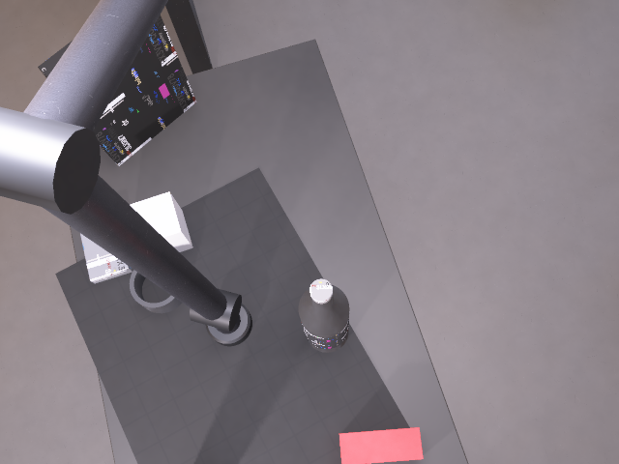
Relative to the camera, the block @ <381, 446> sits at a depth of 1023 millimeters.
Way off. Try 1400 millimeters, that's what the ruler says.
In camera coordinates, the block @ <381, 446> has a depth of 1400 millimeters.
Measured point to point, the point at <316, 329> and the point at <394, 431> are 304 millimeters apart.
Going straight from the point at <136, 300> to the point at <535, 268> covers 1819 millimeters.
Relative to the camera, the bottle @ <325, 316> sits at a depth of 1274 millimeters.
